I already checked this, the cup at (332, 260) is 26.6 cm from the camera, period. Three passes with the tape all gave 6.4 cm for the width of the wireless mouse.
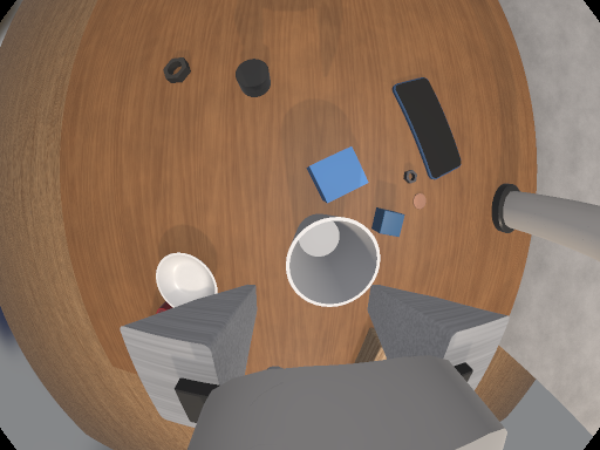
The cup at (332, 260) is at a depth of 26.6 cm.
